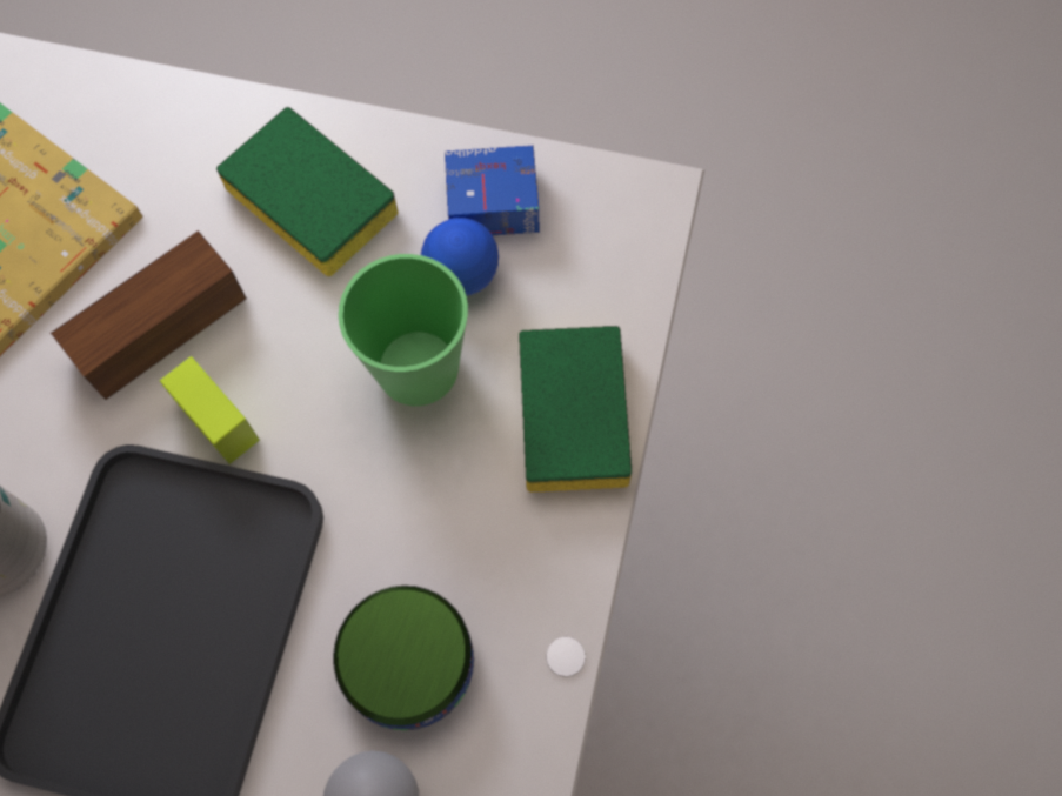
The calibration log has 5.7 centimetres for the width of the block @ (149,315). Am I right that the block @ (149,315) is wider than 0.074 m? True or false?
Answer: false
